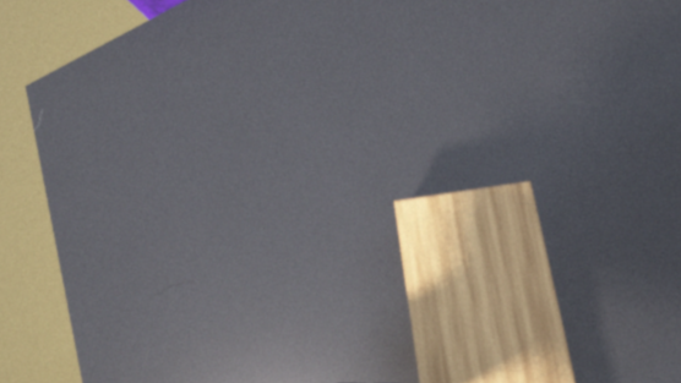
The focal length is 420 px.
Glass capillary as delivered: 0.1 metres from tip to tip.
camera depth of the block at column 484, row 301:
0.113 metres
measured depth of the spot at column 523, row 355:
0.109 metres
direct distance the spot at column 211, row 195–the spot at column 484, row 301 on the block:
0.114 metres
